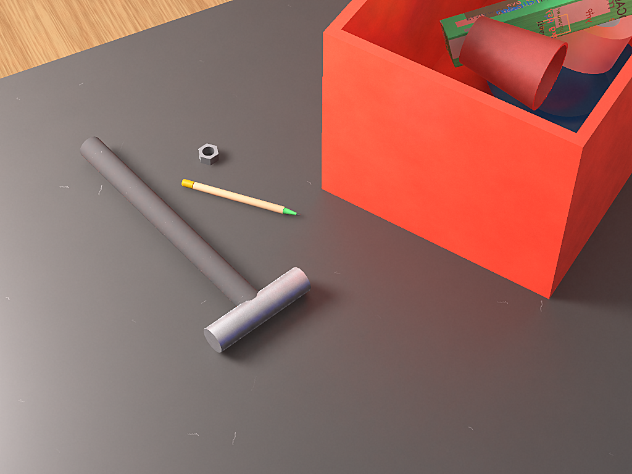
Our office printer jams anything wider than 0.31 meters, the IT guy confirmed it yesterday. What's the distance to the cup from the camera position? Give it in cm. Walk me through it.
Actual size ≈ 6.0 cm
Endpoints: (497, 86), (525, 30)
Size in the image = √((525 - 497)² + (86 - 30)²) = 63 px
Focal length ≈ 1450 px
Distance = focal length · actual size / size in the image = 1450 · 6.0 / 63 = 138.1 cm
